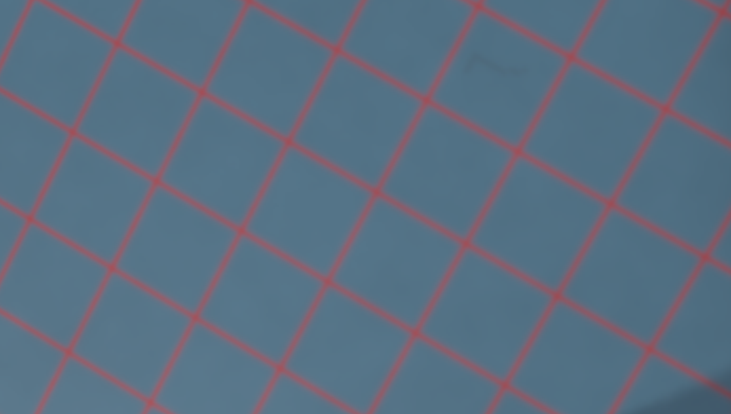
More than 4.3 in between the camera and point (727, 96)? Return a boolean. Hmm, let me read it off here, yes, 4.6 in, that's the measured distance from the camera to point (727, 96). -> true
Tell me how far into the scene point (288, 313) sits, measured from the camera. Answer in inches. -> 5.1 in
